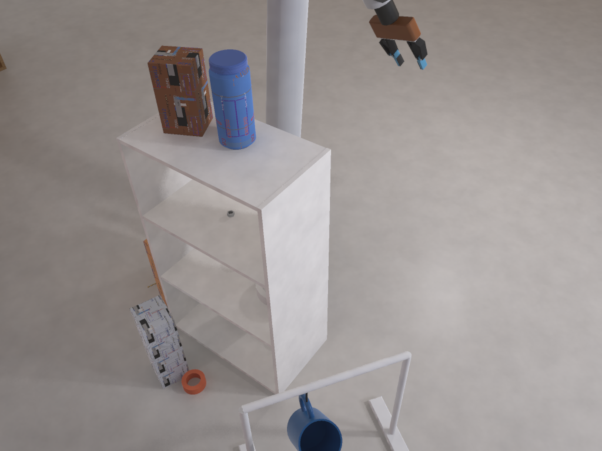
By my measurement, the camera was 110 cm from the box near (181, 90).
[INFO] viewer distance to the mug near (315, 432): 120.6 cm
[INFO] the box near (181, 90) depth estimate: 110 cm
